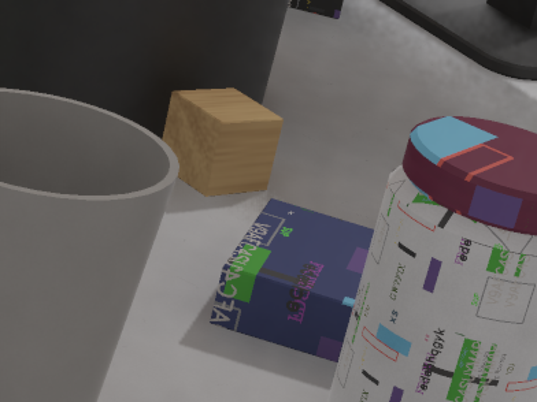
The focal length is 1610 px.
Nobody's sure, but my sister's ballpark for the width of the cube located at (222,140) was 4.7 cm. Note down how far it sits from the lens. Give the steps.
Physical span ≈ 5.4 cm
Edge pixels: (165, 130), (274, 153)
Apparent span = √((274 - 165)² + (153 - 130)²) = 111 px
Distance from the camera = focal length · physical span / apparent span = 1610 · 5.4 / 111 = 78.3 cm
